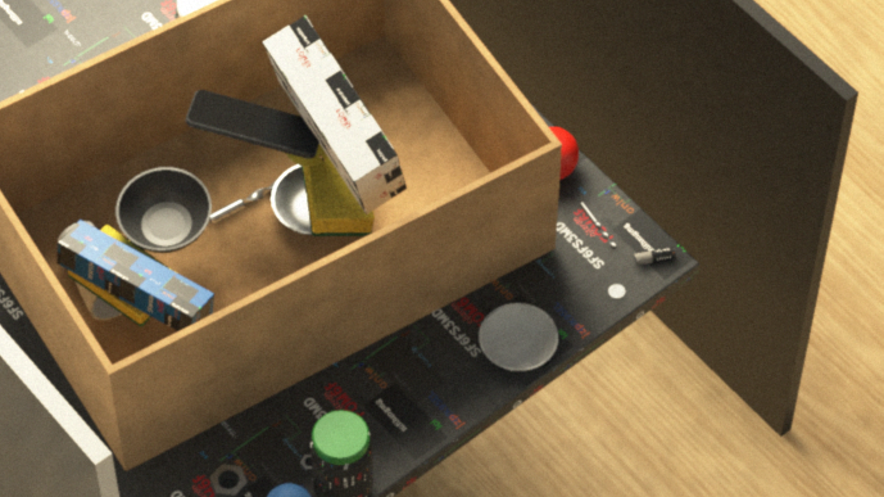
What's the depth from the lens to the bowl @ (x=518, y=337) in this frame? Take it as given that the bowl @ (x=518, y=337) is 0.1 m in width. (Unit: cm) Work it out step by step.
True size ~ 10.0 cm, as given
Edges: (479, 337), (557, 337)
Size in the image = 557 - 479 = 78 px
Focal length ~ 2940 px
Distance = focal length * true size / size in the image = 2940 * 10.0 / 78 = 376.9 cm
